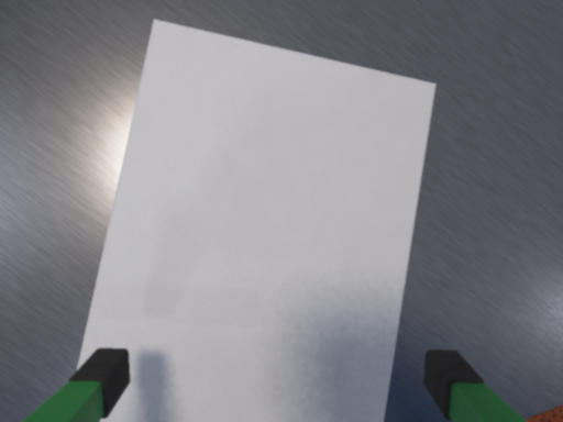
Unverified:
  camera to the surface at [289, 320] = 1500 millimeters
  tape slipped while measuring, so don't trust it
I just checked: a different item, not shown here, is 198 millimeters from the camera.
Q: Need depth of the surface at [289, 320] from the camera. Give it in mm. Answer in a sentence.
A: Measured from the camera, the surface at [289, 320] is 138 millimeters away.
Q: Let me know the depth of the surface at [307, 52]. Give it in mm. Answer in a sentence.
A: The surface at [307, 52] is at a depth of 217 millimeters.
